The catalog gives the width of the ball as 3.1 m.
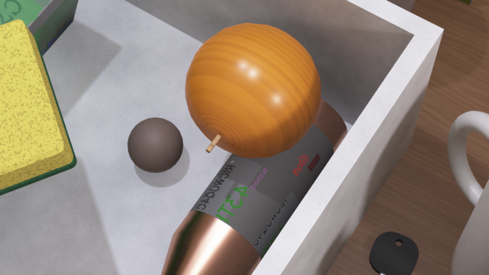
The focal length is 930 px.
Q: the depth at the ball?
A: 51.8 centimetres
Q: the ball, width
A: Roughly 3.1 centimetres. The 3.1 m figure must have the wrong number or unit.
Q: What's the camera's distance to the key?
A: 51.6 centimetres
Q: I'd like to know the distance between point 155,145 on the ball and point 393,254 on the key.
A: 14.5 centimetres
